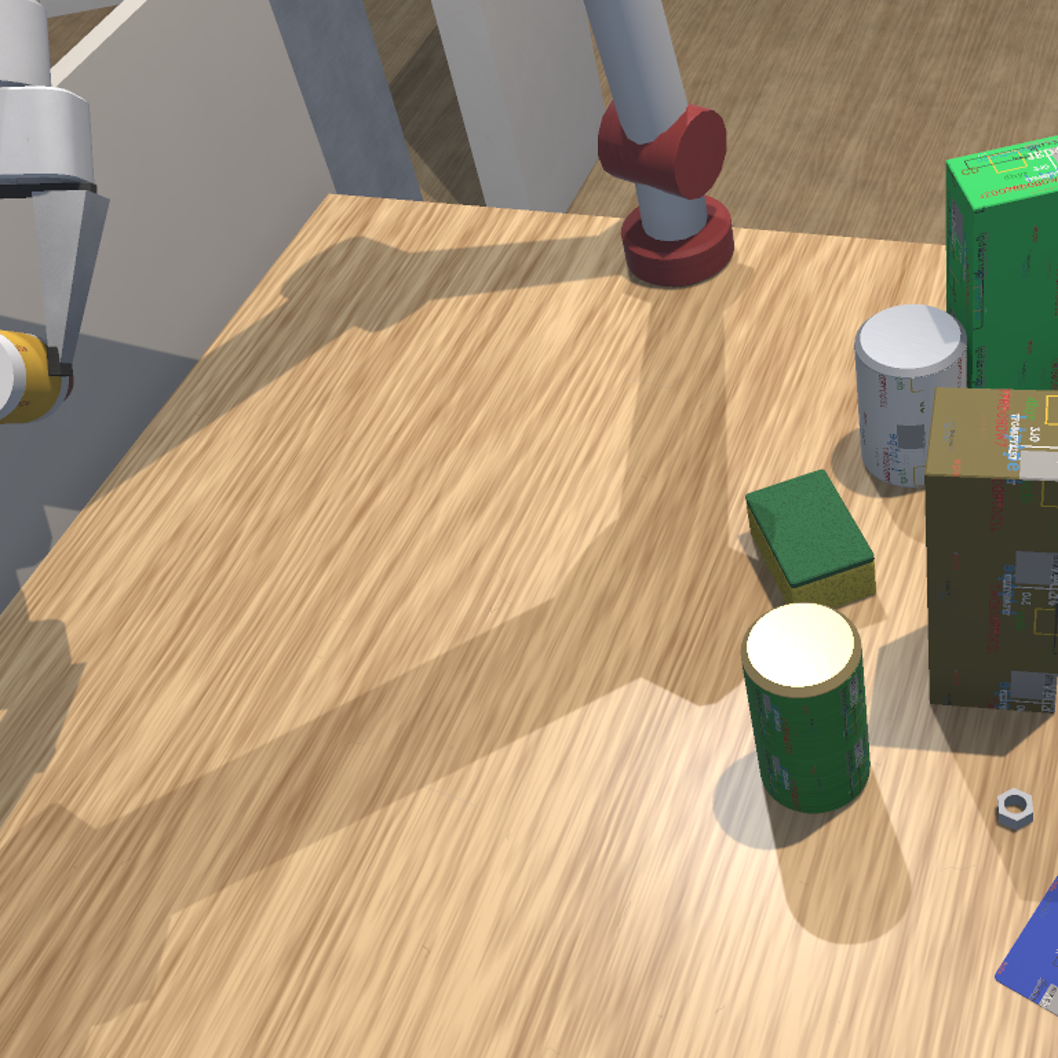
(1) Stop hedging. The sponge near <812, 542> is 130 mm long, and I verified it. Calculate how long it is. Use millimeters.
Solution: 130 mm.
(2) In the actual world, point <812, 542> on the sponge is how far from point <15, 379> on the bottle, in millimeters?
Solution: 664 mm.
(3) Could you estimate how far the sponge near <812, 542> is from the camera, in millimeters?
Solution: 1350 mm.
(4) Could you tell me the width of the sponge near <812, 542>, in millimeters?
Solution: 88 mm.
